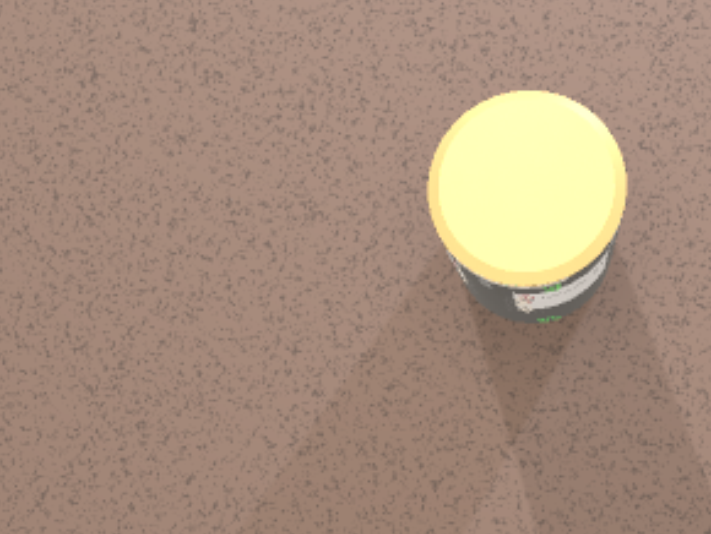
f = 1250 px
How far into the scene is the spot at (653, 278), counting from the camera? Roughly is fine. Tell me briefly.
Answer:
Around 53 centimetres.
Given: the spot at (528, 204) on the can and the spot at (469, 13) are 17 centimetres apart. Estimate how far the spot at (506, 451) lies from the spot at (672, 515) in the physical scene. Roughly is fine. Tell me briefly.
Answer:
Straight line: 8 centimetres.
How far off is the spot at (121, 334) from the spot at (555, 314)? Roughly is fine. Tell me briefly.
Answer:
It comes to 20 centimetres.
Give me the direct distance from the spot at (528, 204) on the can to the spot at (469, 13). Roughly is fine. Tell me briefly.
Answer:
Using the given value, 17 centimetres.
